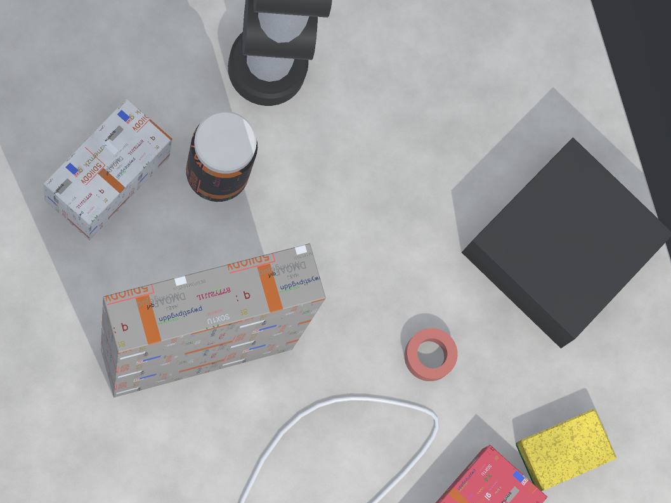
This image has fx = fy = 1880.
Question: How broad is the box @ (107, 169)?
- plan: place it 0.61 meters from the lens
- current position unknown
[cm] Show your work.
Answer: Depth: about 193.3 cm
Edge pixels: (81, 144), (133, 193)
Size in pixels = sqrt((133 - 81)^2 + (193 - 144)^2) = 71 px
Actual size = depth * size in pixels / focal length = 193.3 * 71 / 1880 = 7.3 cm
